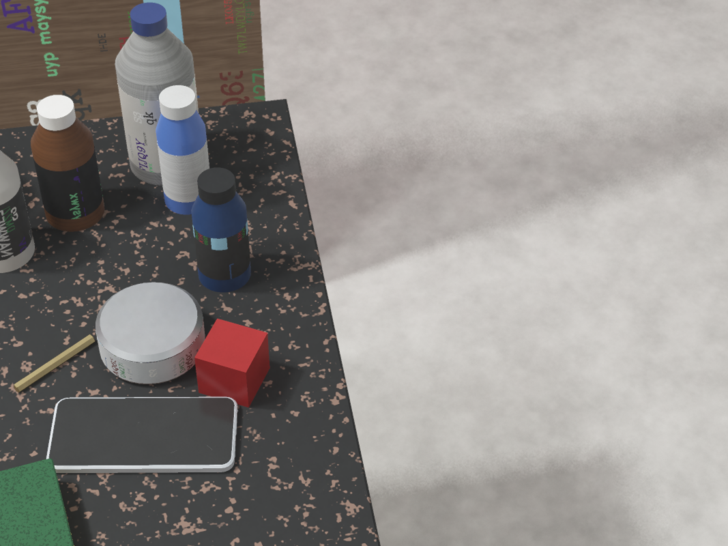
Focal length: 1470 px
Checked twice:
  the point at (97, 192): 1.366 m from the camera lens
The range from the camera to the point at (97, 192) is 1.366 m.
